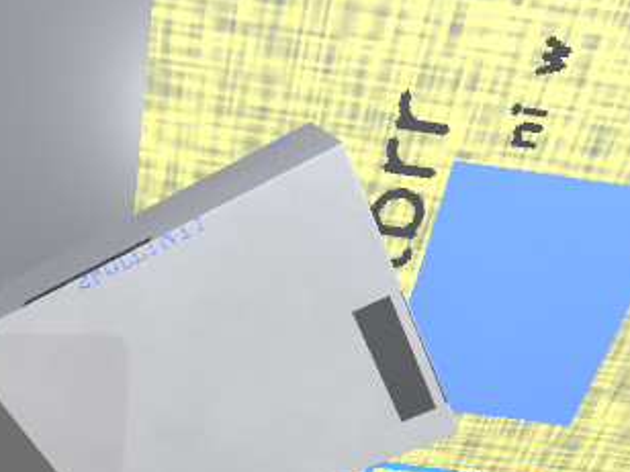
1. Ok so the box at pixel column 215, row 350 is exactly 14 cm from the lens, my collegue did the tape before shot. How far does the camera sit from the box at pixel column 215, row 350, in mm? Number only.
140
